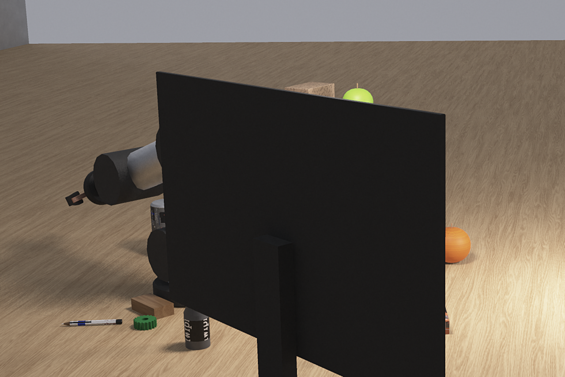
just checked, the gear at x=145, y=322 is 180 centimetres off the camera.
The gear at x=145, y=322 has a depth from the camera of 180 centimetres.
